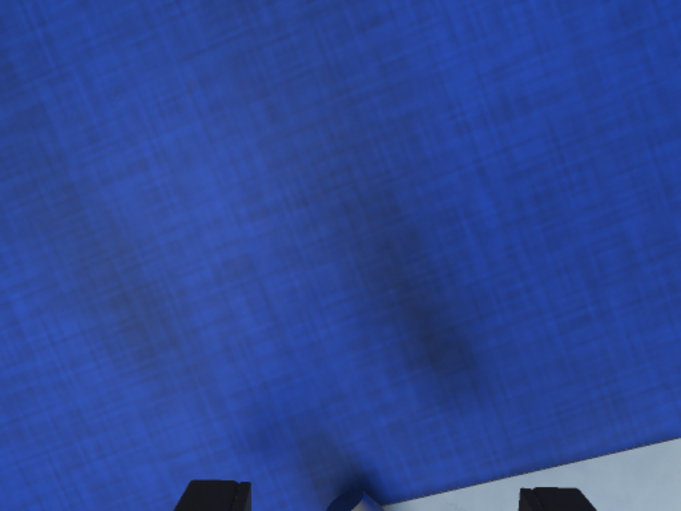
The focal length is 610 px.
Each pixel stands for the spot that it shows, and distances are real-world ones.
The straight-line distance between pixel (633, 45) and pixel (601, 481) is 3 inches.
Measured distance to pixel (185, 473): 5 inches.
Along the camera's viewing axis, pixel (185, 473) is 5 inches out.
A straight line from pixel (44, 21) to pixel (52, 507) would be 4 inches long.
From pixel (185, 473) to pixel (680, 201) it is 4 inches.
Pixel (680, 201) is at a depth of 5 inches.
